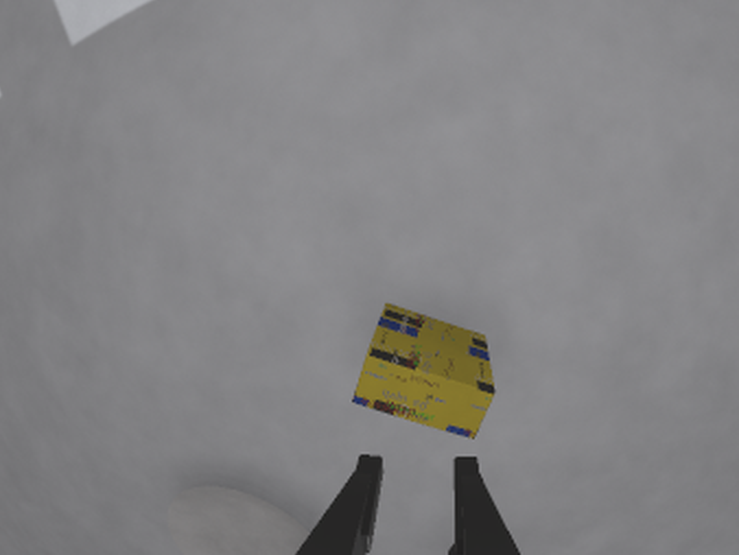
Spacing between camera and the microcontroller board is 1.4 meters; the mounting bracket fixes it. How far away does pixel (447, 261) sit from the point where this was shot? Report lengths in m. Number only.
0.34
